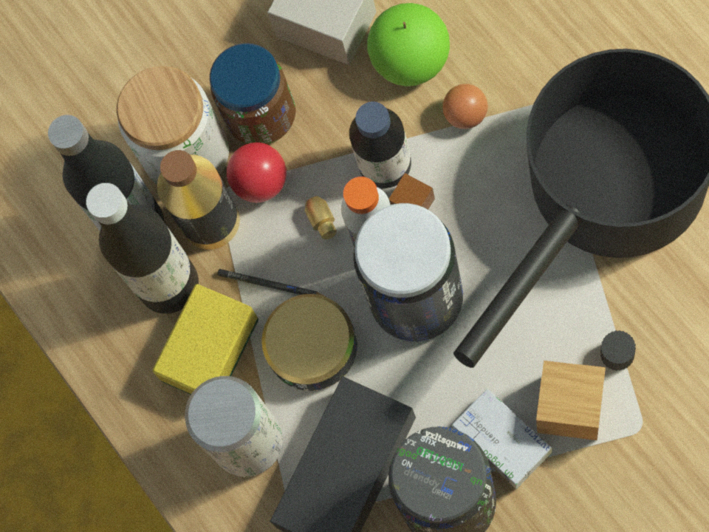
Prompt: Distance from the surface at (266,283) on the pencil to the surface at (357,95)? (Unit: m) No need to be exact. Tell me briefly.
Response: roughly 0.2 meters

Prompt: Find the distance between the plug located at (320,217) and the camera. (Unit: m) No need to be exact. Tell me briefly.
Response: Close to 1.5 meters.

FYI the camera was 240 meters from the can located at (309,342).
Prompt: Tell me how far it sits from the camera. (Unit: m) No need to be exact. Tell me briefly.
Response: That 240 meters doesn't fit this picture. I'd estimate 1.5 meters.

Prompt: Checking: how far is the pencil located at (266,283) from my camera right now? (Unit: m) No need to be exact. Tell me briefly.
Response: It's roughly 1.5 meters from the lens.

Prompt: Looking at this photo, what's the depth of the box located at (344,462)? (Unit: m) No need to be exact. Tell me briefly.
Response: Approximately 1.5 meters.

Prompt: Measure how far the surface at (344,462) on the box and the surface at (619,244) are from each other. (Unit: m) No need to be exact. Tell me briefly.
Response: Looks like 0.3 meters.

